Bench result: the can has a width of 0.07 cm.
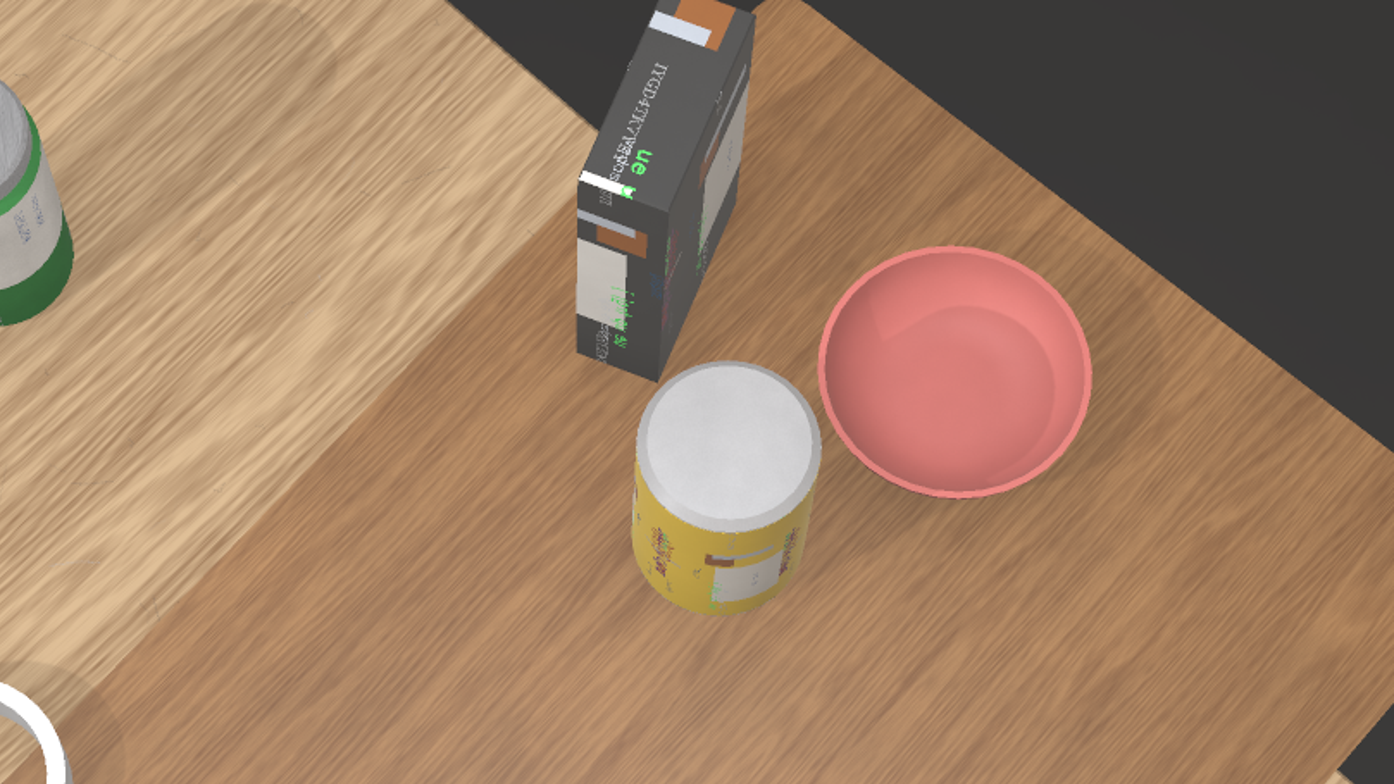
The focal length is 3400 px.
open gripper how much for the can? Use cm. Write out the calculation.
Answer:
0.07 cm can't be right, so I'll go by the picture.
Depth: about 135.4 cm
Opposite edges: (635, 477), (811, 499)
Span in pixels = sqrt((811 - 635)^2 + (499 - 477)^2) = 177 px
True span = depth * span in pixels / focal length = 135.4 * 177 / 3400 = 7.0 cm
